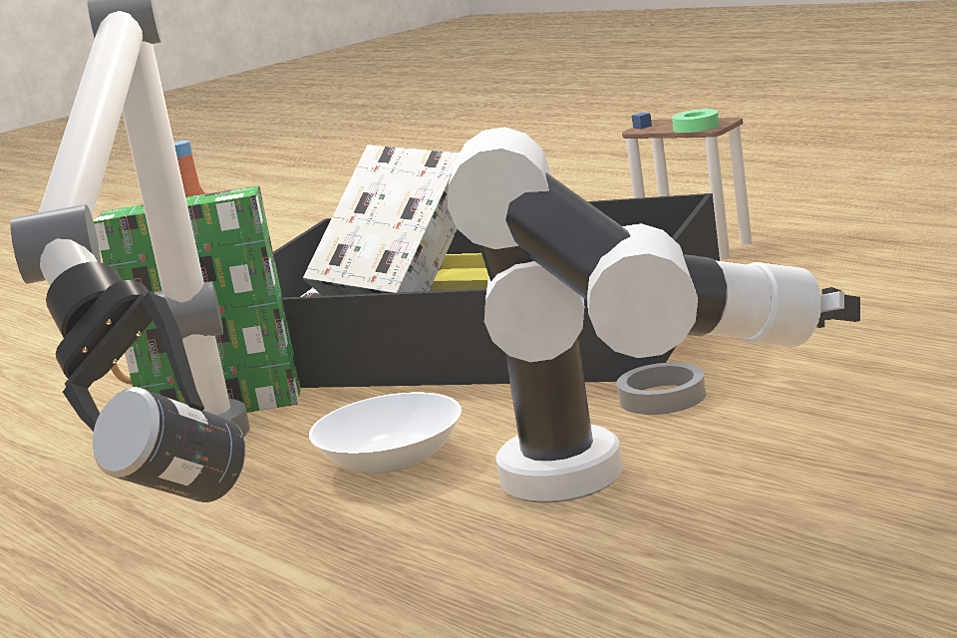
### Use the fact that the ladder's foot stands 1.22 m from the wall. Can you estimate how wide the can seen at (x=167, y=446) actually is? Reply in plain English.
0.07 m, roughly.

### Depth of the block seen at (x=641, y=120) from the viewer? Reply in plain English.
Around 2.23 m.

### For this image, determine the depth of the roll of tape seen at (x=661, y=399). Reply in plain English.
The camera is 1.67 m from the roll of tape seen at (x=661, y=399).

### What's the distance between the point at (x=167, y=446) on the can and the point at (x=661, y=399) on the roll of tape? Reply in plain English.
approx 0.64 m

